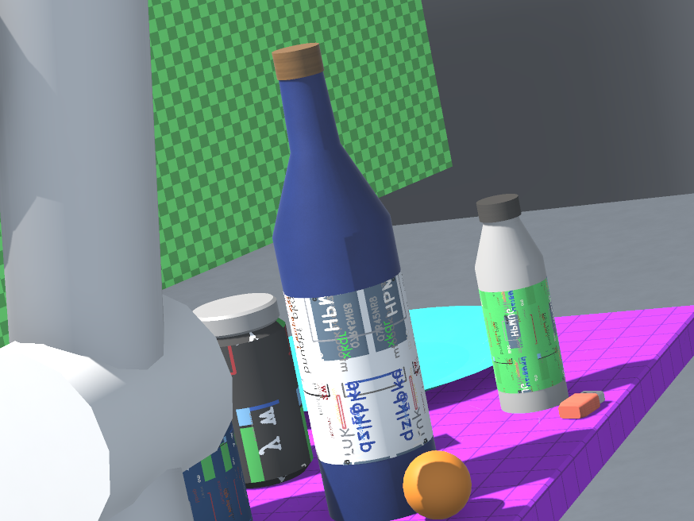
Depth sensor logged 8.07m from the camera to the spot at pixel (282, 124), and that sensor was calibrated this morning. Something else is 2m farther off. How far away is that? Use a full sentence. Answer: That comes to 10.07m.
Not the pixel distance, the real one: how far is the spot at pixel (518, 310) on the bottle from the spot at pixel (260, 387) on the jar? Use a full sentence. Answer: The 3D distance between the spot at pixel (518, 310) on the bottle and the spot at pixel (260, 387) on the jar comes to 0.23m.
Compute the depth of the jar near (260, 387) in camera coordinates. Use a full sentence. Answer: The camera sees the jar near (260, 387) at a depth of 1.86m.
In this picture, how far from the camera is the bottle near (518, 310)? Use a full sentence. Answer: The distance between the lens and the bottle near (518, 310) is 1.92m.
